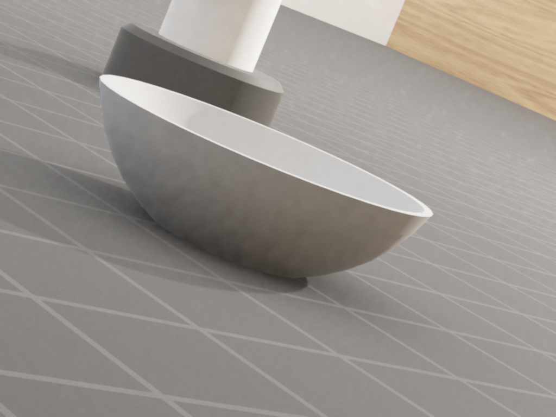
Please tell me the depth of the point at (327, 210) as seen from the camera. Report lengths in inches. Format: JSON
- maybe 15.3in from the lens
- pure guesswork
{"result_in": 20.6}

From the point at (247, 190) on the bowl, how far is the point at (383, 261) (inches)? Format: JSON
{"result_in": 7}

